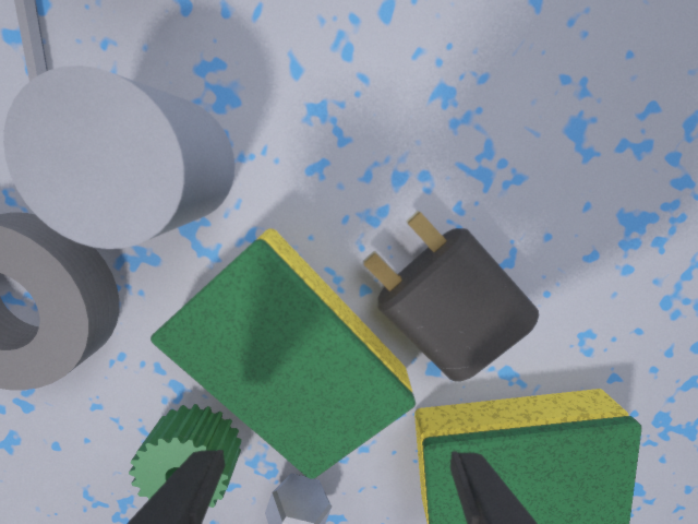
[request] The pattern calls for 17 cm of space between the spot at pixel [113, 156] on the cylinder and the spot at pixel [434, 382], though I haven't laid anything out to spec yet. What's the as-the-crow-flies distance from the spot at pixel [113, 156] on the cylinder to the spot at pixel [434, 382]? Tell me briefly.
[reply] My estimate is 14.7 cm.
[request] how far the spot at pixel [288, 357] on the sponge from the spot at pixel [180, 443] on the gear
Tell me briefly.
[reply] Roughly 6.3 cm.
